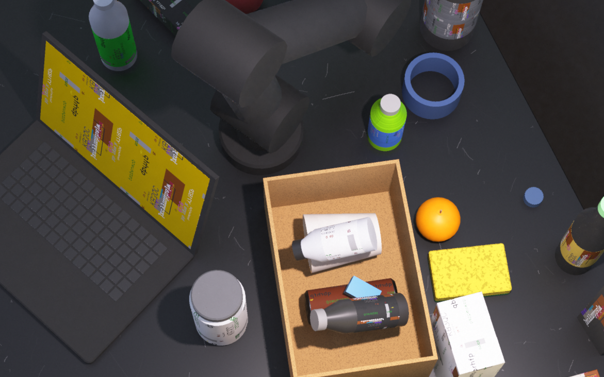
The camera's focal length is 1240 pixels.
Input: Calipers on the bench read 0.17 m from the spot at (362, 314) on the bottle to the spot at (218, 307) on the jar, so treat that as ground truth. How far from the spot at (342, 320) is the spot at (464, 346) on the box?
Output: Between the spot at (464, 346) on the box and the spot at (342, 320), the distance is 0.15 m.
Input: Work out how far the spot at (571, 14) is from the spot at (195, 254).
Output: The Euclidean distance from the spot at (571, 14) to the spot at (195, 254) measures 0.61 m.
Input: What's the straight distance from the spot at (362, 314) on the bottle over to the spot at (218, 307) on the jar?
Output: A straight line from the spot at (362, 314) on the bottle to the spot at (218, 307) on the jar would be 0.17 m long.
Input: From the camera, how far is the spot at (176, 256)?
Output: The z-distance from the camera to the spot at (176, 256) is 1.6 m.
